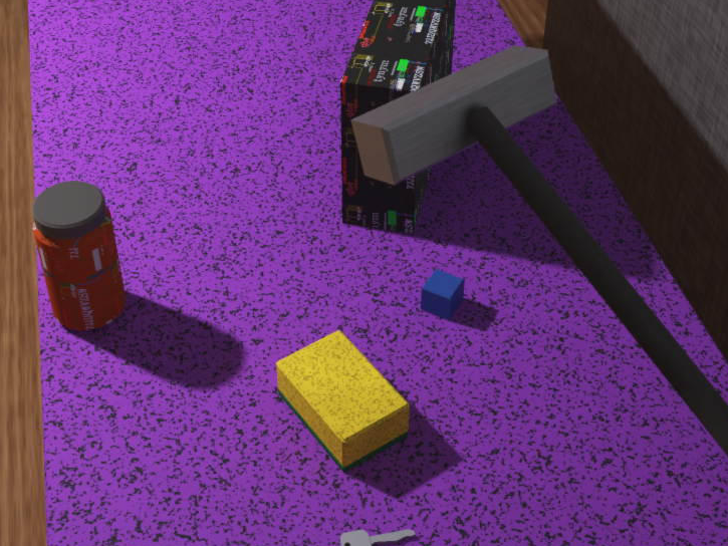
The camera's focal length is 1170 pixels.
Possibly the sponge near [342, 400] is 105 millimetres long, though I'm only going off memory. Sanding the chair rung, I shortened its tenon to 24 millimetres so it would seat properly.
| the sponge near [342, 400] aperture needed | 67 millimetres |
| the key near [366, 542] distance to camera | 796 millimetres |
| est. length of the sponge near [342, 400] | 97 millimetres |
